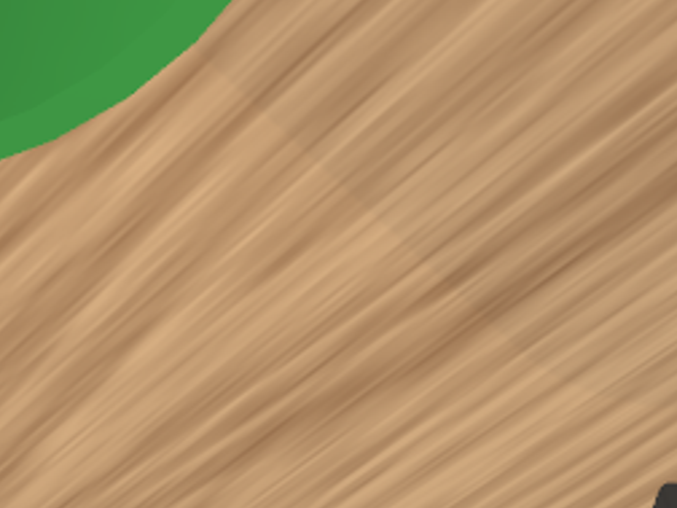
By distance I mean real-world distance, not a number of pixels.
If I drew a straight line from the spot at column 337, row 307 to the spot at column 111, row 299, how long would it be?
3.6 centimetres

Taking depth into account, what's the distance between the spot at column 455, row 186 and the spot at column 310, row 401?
4.8 centimetres

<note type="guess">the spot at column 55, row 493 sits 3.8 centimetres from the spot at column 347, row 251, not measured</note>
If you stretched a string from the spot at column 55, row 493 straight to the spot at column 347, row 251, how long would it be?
7.3 centimetres

